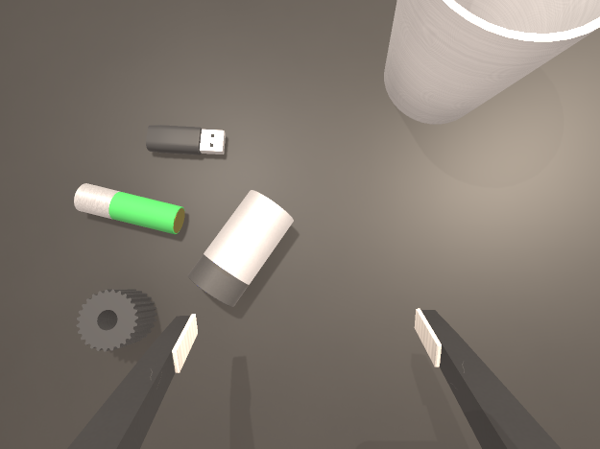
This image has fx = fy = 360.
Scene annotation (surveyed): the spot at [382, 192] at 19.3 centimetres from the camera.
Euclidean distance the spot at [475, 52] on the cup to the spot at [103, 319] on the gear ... 18.5 centimetres.
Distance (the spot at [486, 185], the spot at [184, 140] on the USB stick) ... 16.2 centimetres.
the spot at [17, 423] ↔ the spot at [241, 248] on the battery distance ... 13.4 centimetres.
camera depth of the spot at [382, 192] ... 19.3 centimetres.
